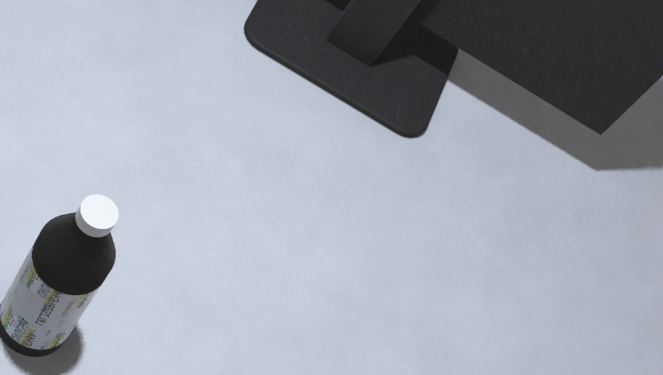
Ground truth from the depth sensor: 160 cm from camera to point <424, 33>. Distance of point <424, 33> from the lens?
160 cm
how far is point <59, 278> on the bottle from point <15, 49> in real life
33 cm
